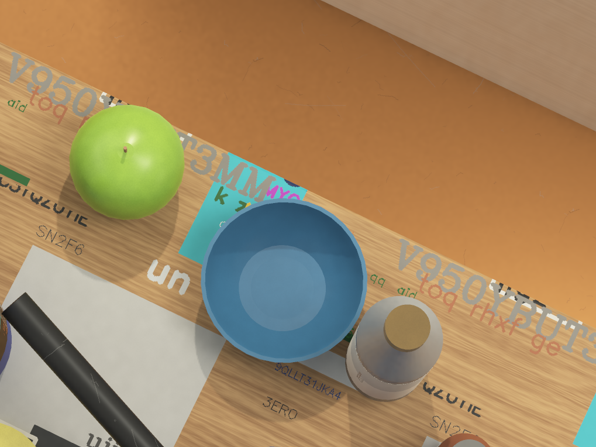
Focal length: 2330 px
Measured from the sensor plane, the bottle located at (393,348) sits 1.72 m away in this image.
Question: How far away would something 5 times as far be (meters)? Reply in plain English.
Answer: That would be 8.6 m.

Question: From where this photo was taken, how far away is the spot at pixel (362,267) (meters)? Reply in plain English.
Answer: The camera depth at the spot at pixel (362,267) is 1.88 m.

